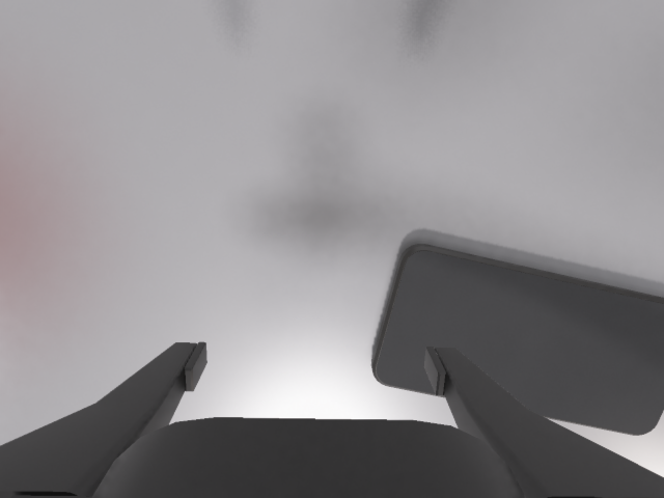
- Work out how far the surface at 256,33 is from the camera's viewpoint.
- 19.3cm.
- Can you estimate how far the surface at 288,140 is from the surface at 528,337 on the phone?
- 15.1cm.
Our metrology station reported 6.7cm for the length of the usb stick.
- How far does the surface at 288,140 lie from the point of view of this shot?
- 20.4cm.
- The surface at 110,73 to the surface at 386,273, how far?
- 15.6cm.
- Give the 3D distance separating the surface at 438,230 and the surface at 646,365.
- 12.9cm.
